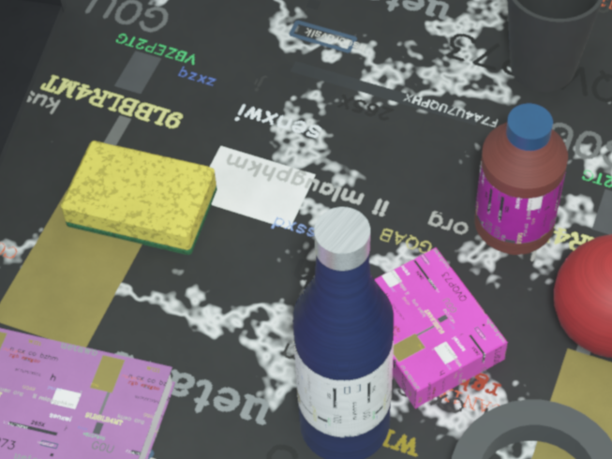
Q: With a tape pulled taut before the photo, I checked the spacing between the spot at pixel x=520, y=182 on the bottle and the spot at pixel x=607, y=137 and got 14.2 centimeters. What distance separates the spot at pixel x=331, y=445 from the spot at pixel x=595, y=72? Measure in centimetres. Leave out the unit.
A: 35.3
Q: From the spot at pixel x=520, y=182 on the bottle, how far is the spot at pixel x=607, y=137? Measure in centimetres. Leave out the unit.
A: 14.2
